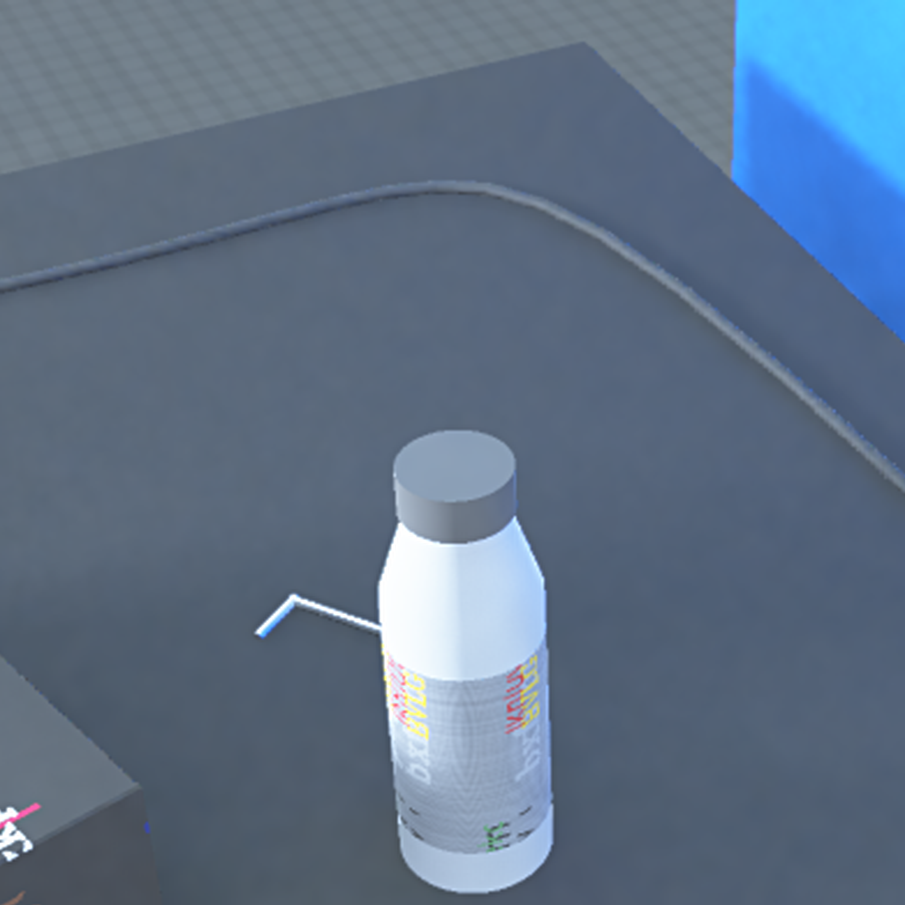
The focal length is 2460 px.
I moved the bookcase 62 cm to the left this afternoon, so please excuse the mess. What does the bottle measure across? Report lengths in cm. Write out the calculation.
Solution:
Distance ≈ 63.1 cm
Edges: (385, 664), (544, 658)
Apparent size = sqrt((544 - 385)^2 + (664 - 658)^2) = 159 px
Real size = distance * apparent size / focal length = 63.1 * 159 / 2460 = 4.1 cm
